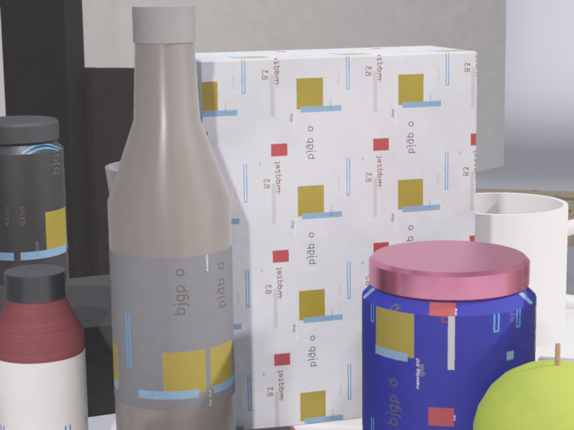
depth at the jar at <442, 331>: 63.1 cm.
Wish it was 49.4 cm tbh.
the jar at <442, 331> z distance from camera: 63.1 cm.
